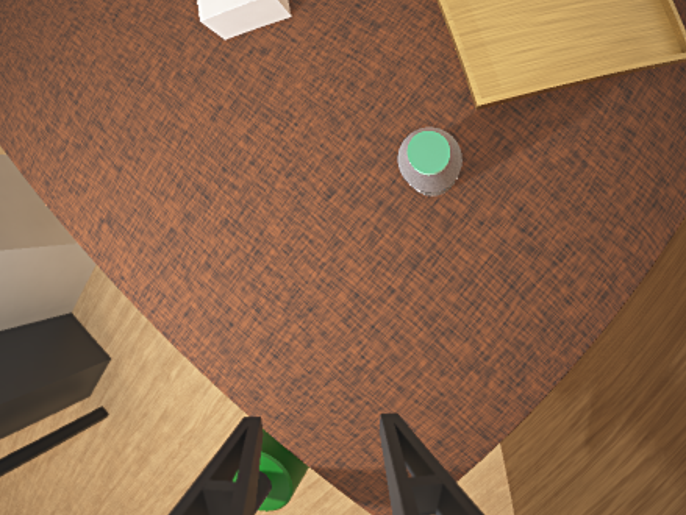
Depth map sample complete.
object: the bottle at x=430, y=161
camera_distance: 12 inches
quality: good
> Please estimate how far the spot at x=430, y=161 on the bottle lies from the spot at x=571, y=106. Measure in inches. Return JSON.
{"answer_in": 8.2}
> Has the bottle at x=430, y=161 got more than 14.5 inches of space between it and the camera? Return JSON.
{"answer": false}
